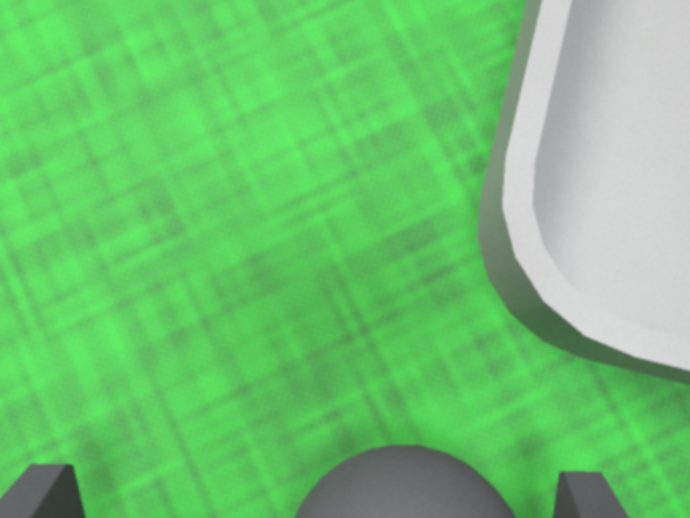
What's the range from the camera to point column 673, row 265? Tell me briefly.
The distance from the camera to point column 673, row 265 is 13.2 cm.
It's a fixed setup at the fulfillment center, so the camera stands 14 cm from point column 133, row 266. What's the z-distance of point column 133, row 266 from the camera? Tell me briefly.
Along the camera's viewing axis, point column 133, row 266 is 14 cm out.
